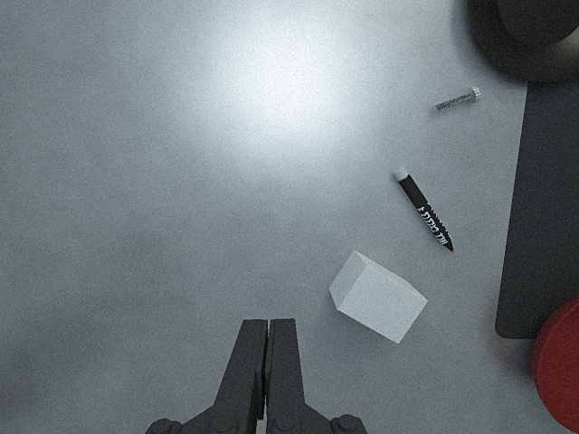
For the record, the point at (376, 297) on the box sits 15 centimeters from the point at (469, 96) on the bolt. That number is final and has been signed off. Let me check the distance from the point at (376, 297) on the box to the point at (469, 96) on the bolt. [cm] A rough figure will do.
15
